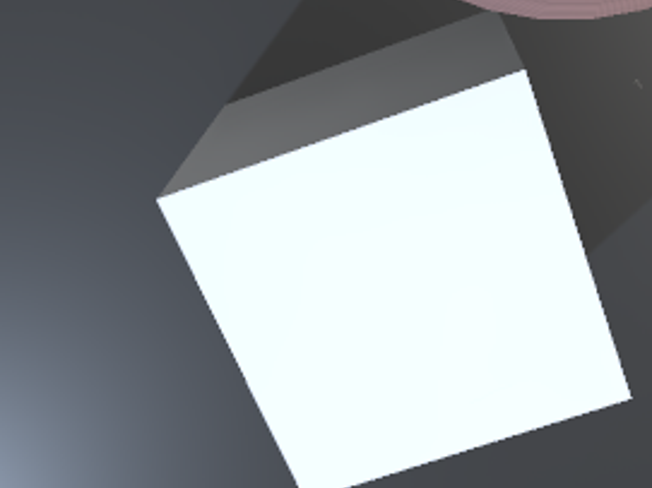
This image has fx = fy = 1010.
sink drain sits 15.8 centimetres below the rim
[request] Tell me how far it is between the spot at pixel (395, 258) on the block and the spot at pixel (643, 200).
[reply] roughly 6.5 centimetres
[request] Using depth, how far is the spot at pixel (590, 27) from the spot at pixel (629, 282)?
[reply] roughly 4.7 centimetres
